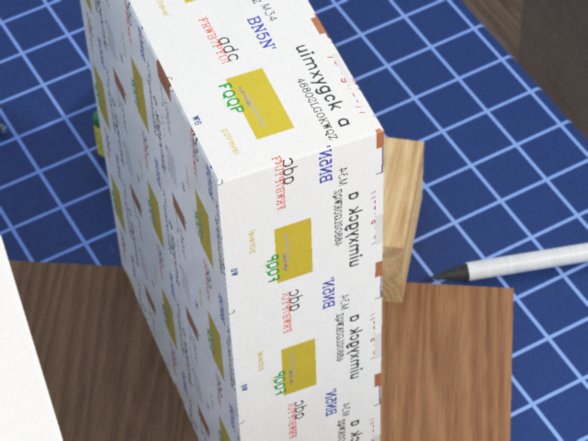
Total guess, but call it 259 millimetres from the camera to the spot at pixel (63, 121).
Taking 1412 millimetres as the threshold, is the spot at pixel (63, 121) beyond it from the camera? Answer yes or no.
no
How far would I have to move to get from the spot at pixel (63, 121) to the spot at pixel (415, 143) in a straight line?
184 millimetres
